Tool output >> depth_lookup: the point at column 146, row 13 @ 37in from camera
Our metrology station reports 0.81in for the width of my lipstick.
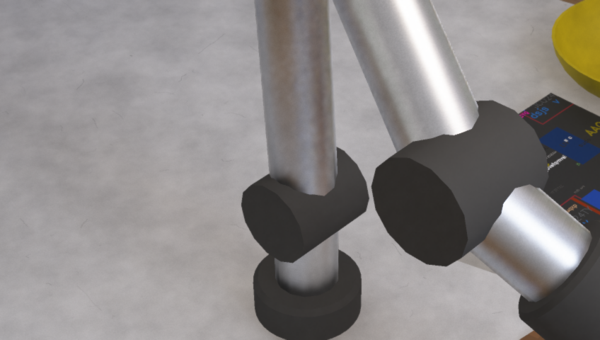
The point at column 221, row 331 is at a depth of 26in.
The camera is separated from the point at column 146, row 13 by 37in.
